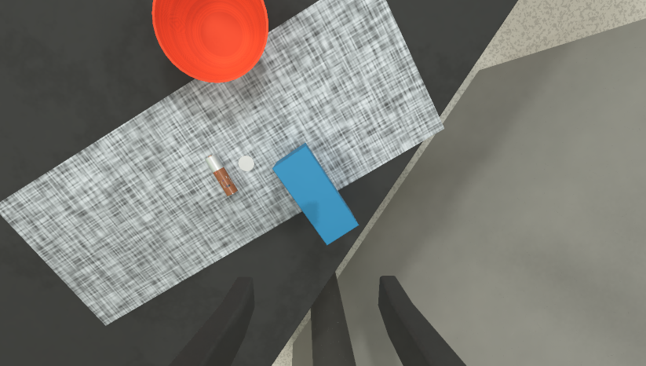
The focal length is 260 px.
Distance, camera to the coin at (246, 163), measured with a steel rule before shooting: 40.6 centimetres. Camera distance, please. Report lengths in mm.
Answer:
406mm
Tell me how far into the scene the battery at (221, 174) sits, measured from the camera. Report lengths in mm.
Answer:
391mm
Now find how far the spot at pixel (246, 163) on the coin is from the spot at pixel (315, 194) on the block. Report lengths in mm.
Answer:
130mm
